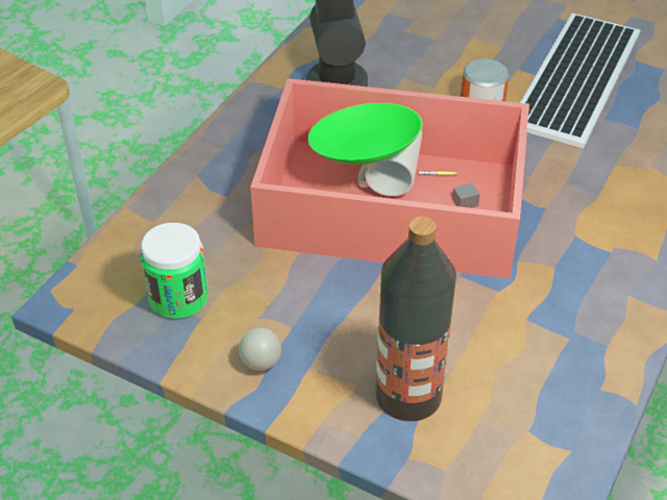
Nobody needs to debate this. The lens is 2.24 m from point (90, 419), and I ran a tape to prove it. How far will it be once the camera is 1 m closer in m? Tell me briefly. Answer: That would be 1.24 m.
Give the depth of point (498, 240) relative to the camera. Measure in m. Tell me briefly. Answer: It's 1.54 m away.
